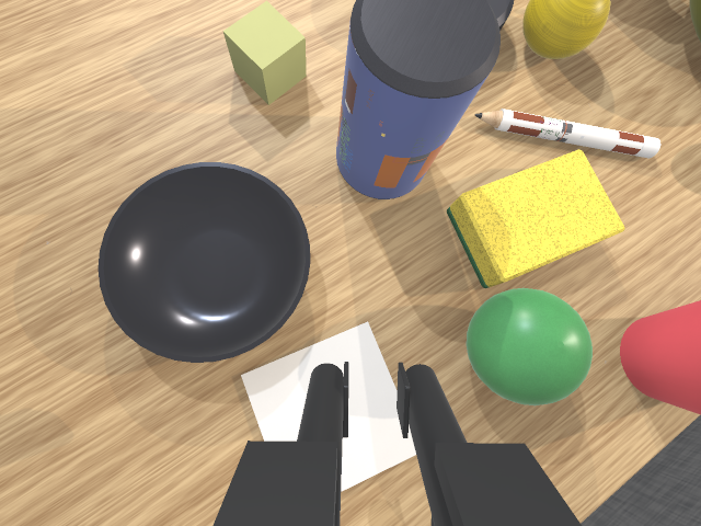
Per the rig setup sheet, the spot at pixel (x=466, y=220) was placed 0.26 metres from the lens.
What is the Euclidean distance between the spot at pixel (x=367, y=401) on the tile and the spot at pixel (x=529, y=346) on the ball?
0.104 metres
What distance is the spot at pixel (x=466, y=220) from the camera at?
0.26 metres
